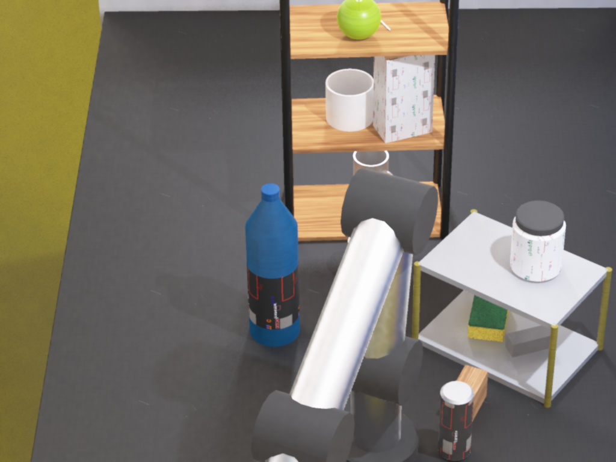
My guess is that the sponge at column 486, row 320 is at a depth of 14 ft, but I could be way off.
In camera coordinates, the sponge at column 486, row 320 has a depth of 11 ft.
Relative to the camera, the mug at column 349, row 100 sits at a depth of 11 ft.
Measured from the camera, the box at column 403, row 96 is 11 ft away.
